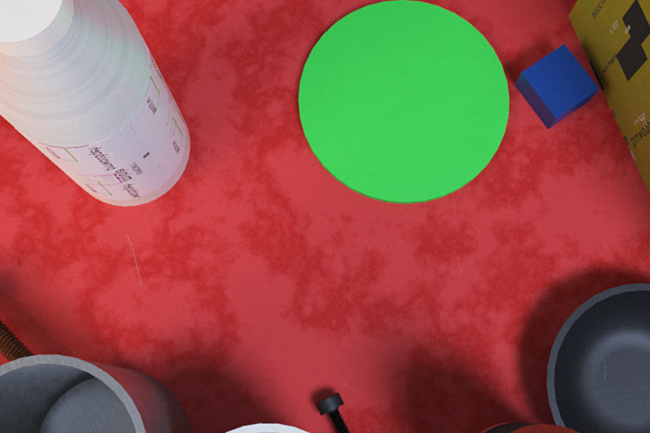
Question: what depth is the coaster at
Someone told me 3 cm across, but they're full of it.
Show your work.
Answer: Actual span ≈ 9.8 cm
Edges: (299, 101), (508, 101)
Apparent span = 508 - 299 = 209 px
Focal length ≈ 1050 px
Distance = focal length × actual span / apparent span = 1050 × 9.8 / 209 = 49.2 cm
